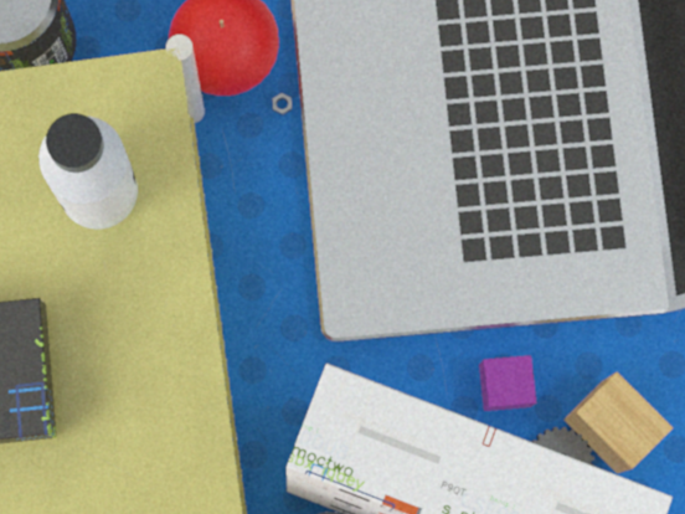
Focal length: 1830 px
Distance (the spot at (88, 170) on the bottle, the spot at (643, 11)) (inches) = 18.1
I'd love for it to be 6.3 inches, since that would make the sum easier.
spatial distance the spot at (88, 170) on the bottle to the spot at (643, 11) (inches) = 18.1
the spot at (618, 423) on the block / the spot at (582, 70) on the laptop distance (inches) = 9.9
